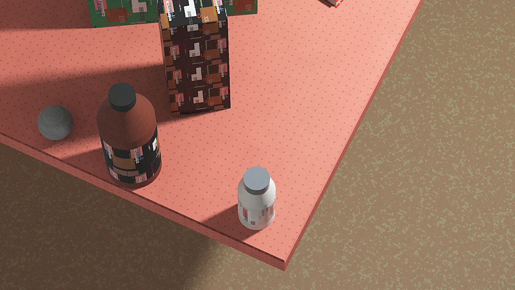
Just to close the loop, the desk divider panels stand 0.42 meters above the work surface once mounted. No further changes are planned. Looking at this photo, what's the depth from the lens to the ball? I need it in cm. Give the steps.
Real span: about 4.2 cm
Edge pixels: (42, 110), (67, 135)
Span in pixels = sqrt((67 - 42)^2 + (135 - 110)^2) = 35 px
Focal length: about 1300 px
Depth = focal length * real span / span in pixels = 1300 * 4.2 / 35 = 156.0 cm
